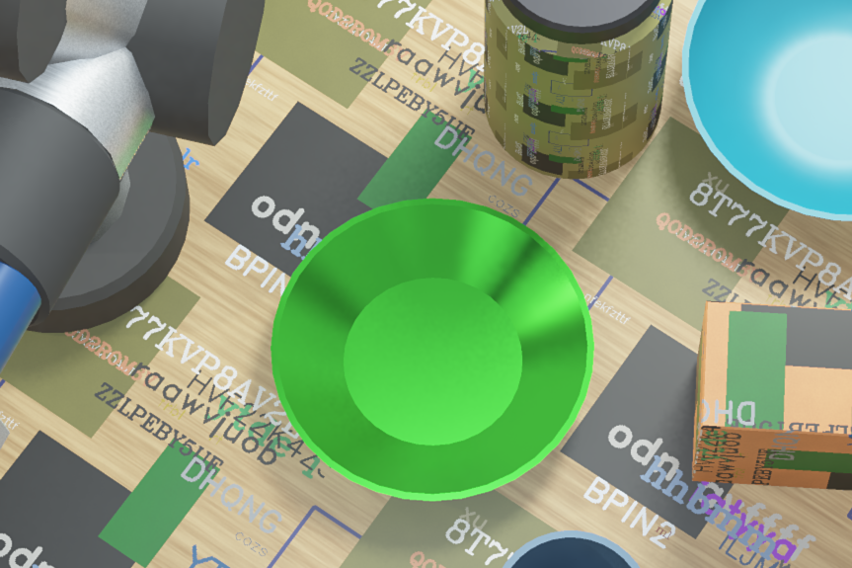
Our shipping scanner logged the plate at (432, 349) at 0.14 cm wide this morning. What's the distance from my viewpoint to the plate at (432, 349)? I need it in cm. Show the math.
0.14 cm can't be right, so I'll go by the picture.
Actual size ~ 14.4 cm
Edge pixels: (271, 364), (593, 334)
Apparent size = sqrt((593 - 271)**2 + (364 - 334)**2) = 323 px
Focal length ~ 3550 px
Depth = focal length * actual size / apparent size = 3550 * 14.4 / 323 = 158.3 cm
